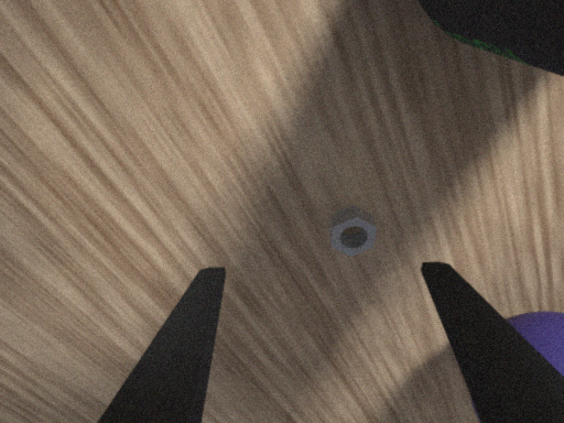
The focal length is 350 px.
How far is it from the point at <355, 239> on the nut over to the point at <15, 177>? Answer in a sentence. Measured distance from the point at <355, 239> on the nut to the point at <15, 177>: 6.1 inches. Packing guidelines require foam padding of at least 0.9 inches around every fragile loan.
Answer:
In the real scene, the point at <355, 239> on the nut and the point at <15, 177> are separated by 6.1 inches, point to point.
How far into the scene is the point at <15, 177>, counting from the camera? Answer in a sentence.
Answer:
The camera is separated from the point at <15, 177> by 6.1 inches.
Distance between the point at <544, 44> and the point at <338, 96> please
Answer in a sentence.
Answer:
Taking depth into account, the point at <544, 44> and the point at <338, 96> are 3 inches apart.
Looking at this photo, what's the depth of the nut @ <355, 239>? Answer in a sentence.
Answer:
The z-distance from the camera to the nut @ <355, 239> is 6.6 inches.
